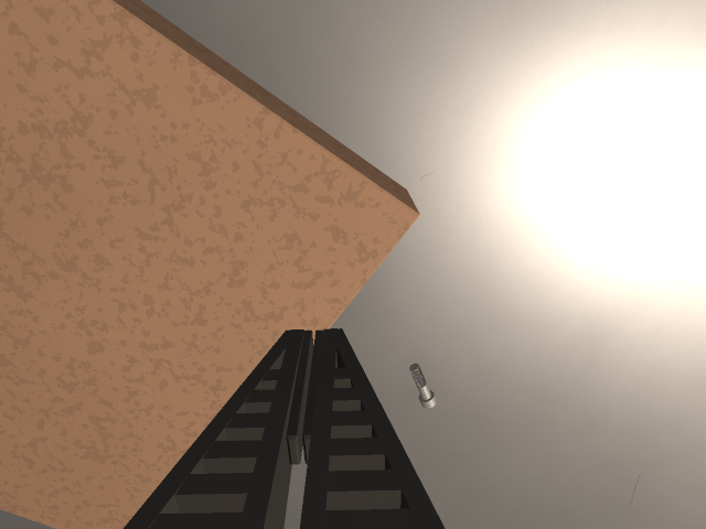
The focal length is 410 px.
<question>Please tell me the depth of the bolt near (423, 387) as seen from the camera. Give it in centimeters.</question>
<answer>The camera is 19.5 centimeters from the bolt near (423, 387).</answer>
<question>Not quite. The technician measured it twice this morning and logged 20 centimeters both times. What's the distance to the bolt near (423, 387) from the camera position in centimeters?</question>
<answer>20 centimeters from the camera.</answer>
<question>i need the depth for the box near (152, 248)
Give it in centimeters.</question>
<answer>It's 13.8 centimeters away.</answer>
